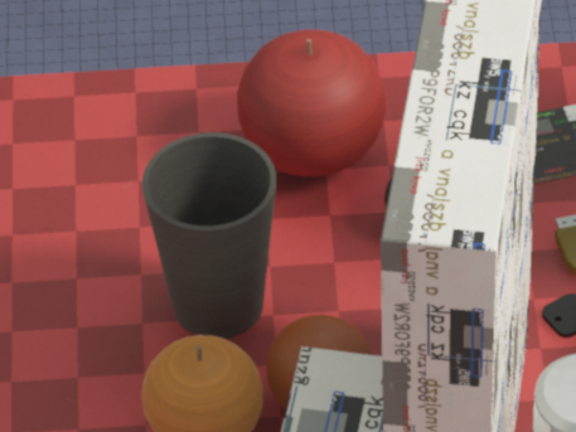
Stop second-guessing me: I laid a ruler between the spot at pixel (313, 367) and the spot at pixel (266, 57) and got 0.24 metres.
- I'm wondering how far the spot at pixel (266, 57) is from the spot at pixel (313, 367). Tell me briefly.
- It comes to 0.24 metres.
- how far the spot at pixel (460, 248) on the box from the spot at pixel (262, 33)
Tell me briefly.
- Straight line: 1.69 metres.
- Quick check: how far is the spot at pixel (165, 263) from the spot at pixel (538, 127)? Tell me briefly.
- I get 0.26 metres.
